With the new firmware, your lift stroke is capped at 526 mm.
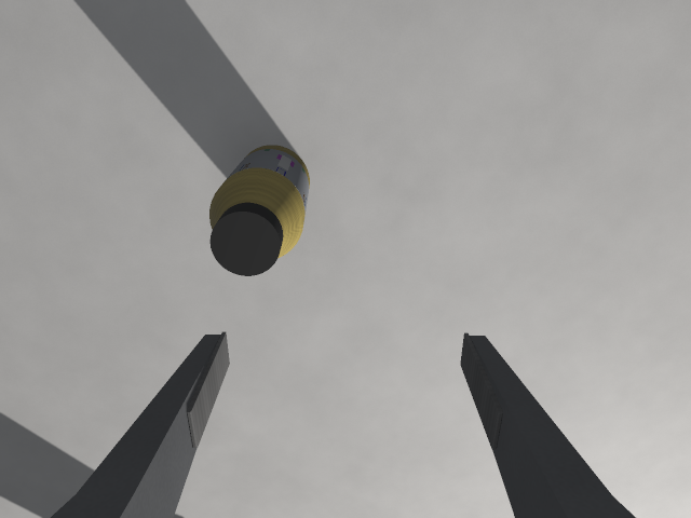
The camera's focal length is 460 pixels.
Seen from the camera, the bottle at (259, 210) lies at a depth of 196 mm.
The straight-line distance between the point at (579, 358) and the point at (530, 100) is 208 mm.
